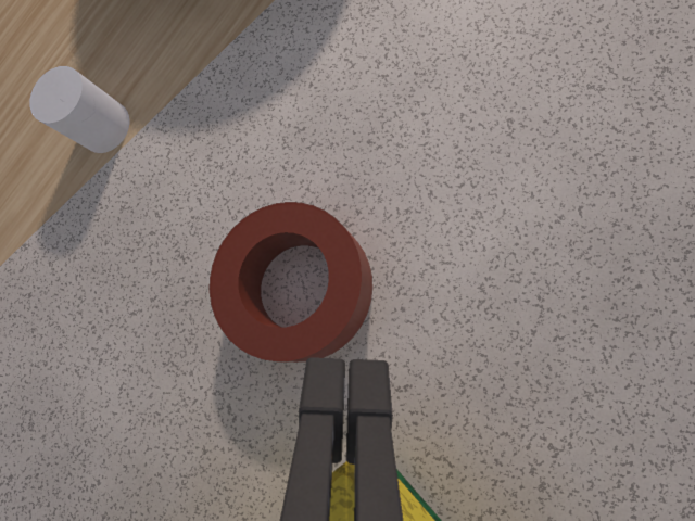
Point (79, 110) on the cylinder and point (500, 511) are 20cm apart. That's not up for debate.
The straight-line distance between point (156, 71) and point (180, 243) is 8cm.
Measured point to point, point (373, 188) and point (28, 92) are 17.4cm apart.
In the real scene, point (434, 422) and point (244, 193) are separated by 10.7cm, point to point.
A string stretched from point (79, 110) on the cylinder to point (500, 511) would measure 20cm.
